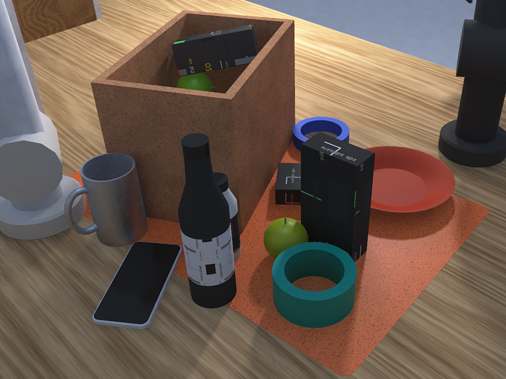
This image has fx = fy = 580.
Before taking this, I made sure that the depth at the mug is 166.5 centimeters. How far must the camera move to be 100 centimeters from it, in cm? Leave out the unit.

66.5

